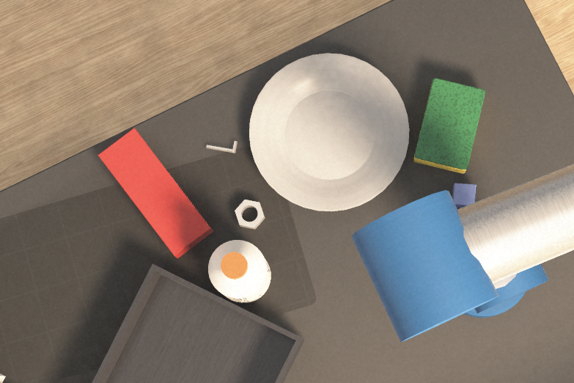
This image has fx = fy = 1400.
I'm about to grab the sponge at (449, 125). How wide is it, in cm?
Maybe 7 centimetres.
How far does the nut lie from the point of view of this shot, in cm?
The nut sits about 171 centimetres away.
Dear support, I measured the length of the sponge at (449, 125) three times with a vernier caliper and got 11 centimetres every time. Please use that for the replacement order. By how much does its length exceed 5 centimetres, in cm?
That comes to 6 centimetres.
